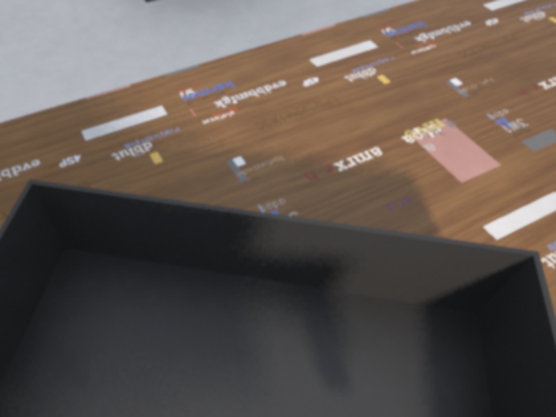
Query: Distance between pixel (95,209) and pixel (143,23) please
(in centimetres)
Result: 202.4 centimeters
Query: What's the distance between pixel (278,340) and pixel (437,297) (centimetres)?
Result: 7.7 centimeters
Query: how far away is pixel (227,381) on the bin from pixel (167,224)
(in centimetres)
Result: 7.4 centimeters
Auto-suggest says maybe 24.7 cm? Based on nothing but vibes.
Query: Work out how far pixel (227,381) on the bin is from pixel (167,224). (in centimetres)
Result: 7.4 centimeters
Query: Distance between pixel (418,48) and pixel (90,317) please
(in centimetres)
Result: 31 centimeters
